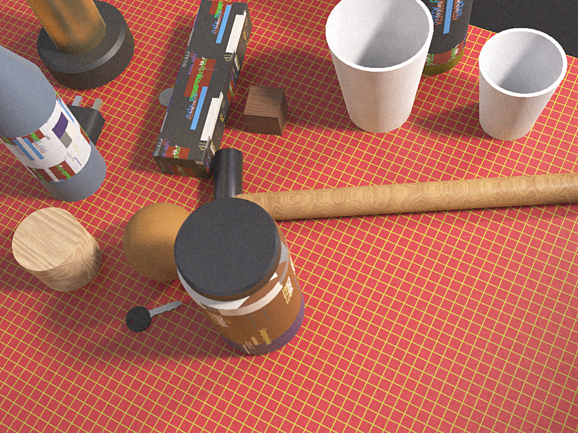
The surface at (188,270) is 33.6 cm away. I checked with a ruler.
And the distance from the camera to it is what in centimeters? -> 33.6 cm
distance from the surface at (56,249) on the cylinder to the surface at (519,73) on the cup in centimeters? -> 31.7 cm
